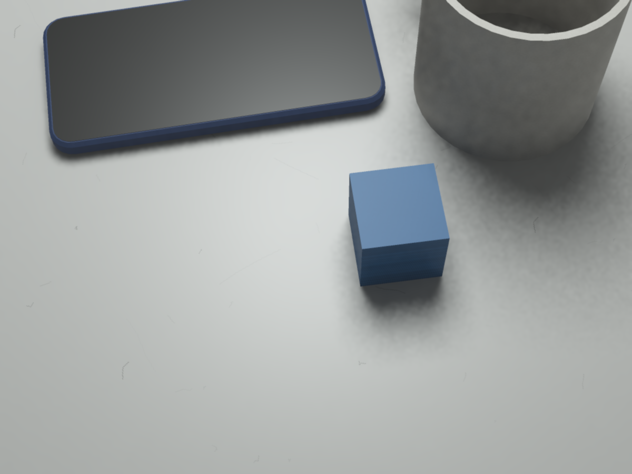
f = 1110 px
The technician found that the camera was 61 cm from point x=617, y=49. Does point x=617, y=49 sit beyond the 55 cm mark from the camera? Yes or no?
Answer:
Yes
